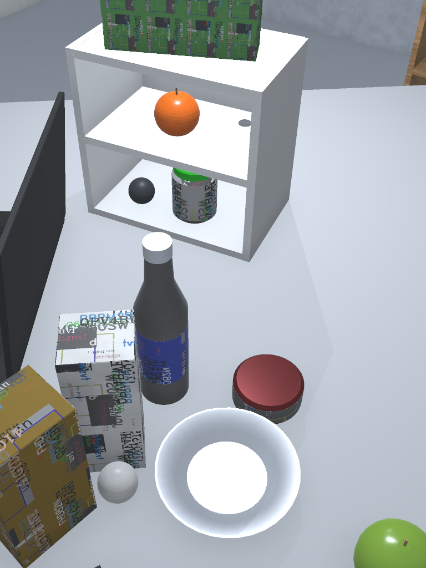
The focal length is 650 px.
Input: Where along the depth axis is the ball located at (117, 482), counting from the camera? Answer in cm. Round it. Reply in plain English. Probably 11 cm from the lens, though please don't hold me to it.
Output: The camera depth at the ball located at (117, 482) is 67 cm.
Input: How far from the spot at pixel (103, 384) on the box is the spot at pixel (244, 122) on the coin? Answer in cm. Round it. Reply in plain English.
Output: The vector from the spot at pixel (244, 122) on the coin to the spot at pixel (103, 384) on the box has a length of 53 cm.
